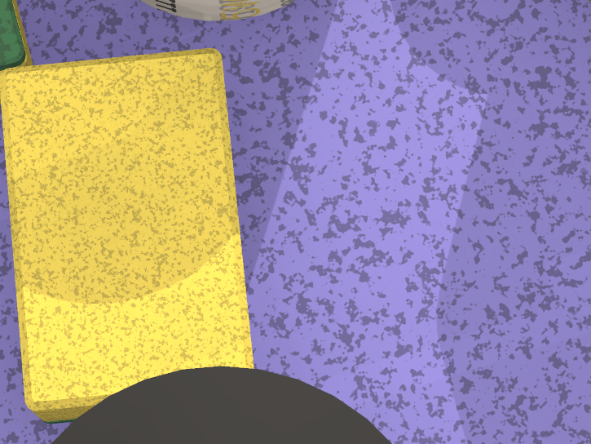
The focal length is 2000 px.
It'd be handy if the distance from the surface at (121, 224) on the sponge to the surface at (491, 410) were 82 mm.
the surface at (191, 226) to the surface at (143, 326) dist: 28 mm
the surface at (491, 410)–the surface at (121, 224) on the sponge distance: 110 mm
